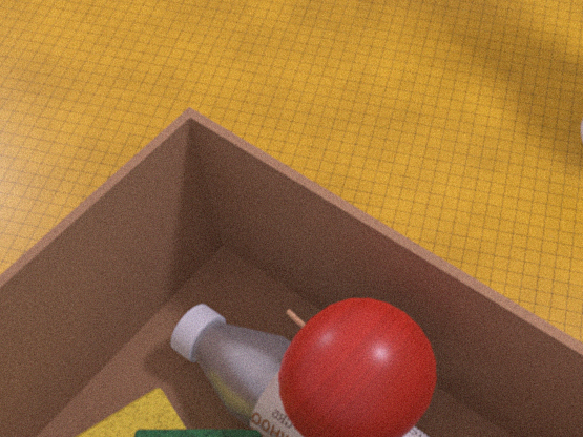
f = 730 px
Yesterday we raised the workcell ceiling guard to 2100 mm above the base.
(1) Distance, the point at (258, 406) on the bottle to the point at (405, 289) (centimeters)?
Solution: About 9.4 centimetres
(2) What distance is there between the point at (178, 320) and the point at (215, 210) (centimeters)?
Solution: About 7 centimetres
